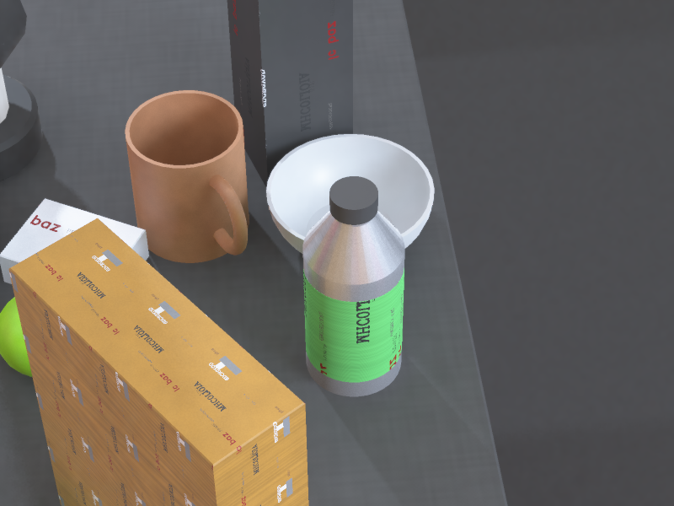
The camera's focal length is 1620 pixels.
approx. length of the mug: 4.8 inches.
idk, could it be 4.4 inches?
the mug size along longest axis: 4.8 inches.
